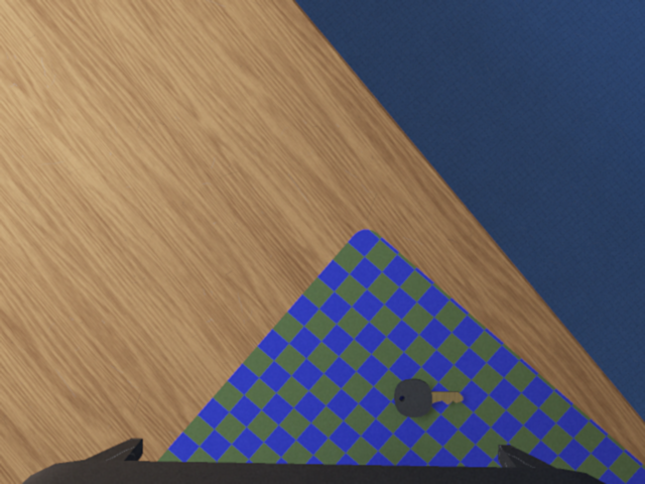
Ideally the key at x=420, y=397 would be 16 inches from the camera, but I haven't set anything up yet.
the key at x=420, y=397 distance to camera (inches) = 14.3
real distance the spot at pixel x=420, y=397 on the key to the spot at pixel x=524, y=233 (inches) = 39.6
